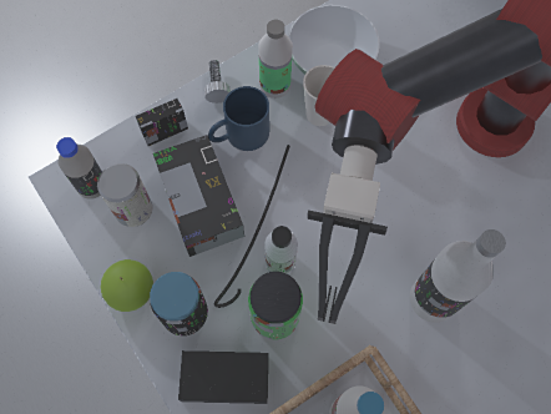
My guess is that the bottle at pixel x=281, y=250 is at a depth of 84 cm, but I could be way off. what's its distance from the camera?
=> About 92.9 cm
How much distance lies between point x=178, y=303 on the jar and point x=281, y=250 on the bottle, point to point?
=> About 16.6 cm
